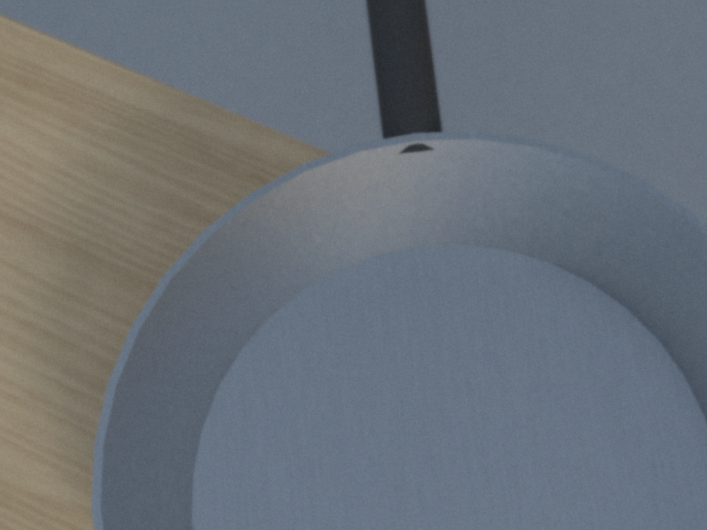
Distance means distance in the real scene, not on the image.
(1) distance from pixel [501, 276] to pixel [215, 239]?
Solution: 0.109 metres
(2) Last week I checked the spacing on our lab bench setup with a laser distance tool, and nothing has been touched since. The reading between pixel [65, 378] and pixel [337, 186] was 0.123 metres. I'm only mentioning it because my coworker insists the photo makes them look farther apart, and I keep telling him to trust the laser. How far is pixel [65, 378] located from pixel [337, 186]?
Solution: 0.123 metres
